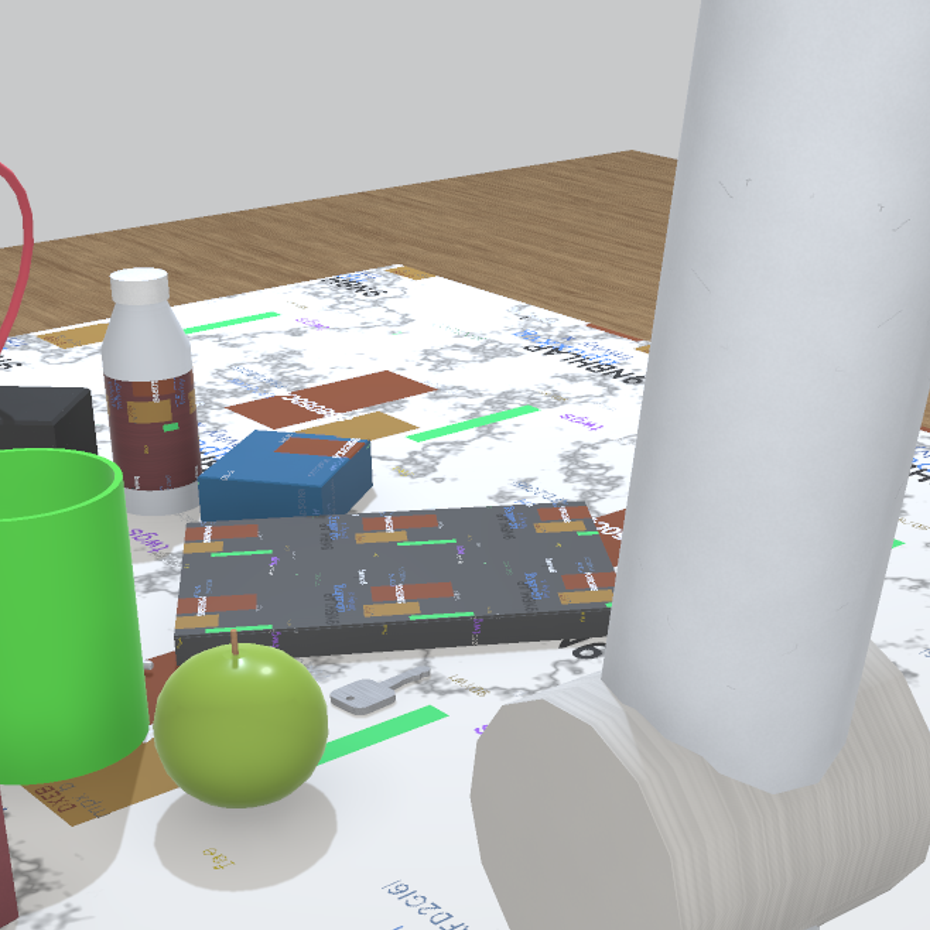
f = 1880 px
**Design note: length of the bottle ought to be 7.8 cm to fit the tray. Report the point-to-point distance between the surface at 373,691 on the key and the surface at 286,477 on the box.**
22 cm

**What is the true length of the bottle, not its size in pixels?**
13.5 cm

